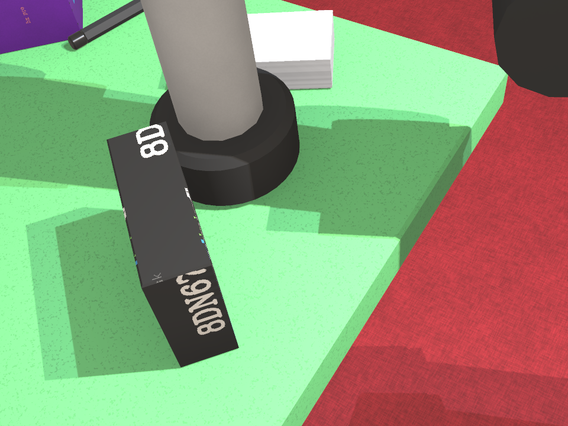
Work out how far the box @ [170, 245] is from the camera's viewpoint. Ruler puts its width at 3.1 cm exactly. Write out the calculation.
Actual size: about 3.1 cm (your figure)
Edge pixels: (134, 256), (202, 234)
Size in pixels = sqrt((202 - 134)^2 + (256 - 234)^2) = 71 px
Focal length: about 730 px
Distance from the camera = focal length * actual size / size in pixels = 730 * 3.1 / 71 = 31.9 cm
